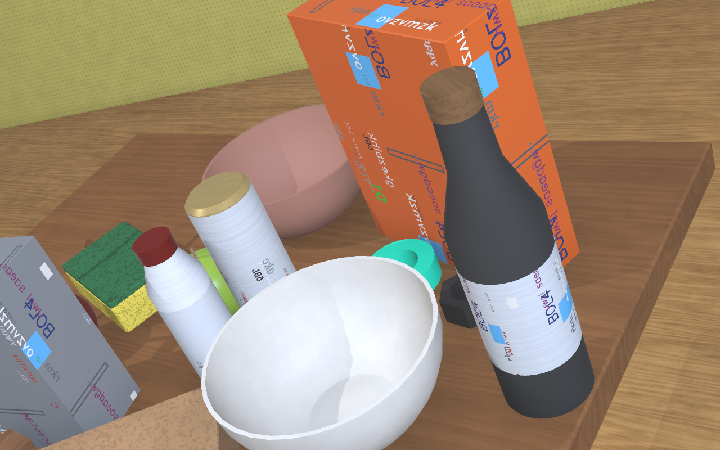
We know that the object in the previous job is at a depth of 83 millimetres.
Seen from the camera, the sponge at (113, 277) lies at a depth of 831 millimetres.
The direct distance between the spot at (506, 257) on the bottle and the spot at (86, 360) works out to 353 millimetres.
